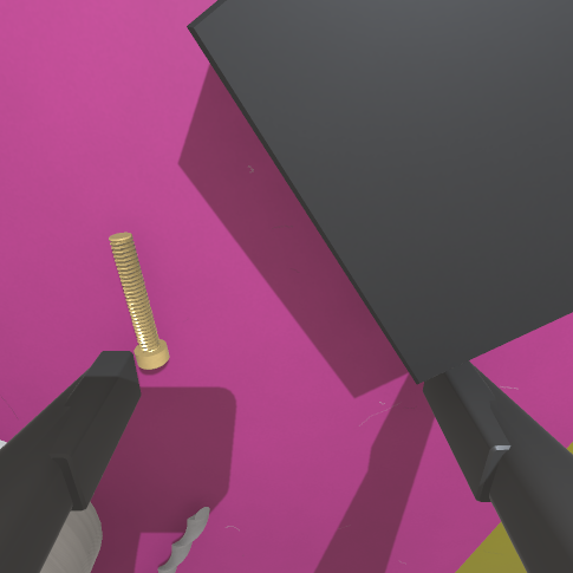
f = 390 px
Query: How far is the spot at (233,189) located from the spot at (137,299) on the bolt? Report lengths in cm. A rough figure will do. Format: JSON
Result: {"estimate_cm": 3}
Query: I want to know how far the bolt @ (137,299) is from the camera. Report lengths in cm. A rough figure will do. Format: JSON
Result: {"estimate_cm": 9}
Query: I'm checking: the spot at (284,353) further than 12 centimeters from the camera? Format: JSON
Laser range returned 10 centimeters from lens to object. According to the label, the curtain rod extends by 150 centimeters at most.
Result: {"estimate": false}
